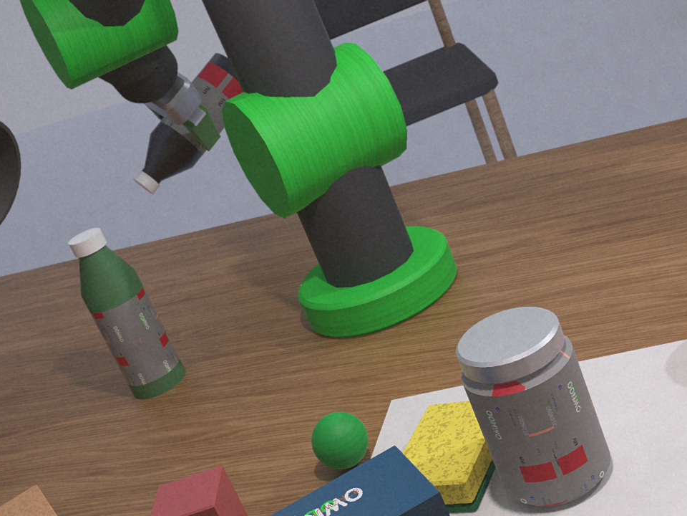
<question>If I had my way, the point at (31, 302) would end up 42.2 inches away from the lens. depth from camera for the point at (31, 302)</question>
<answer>56.3 inches</answer>
